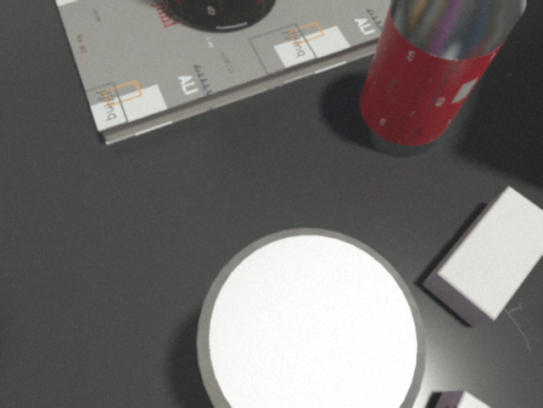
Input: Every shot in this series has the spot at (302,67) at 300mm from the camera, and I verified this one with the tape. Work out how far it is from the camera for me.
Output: 300mm
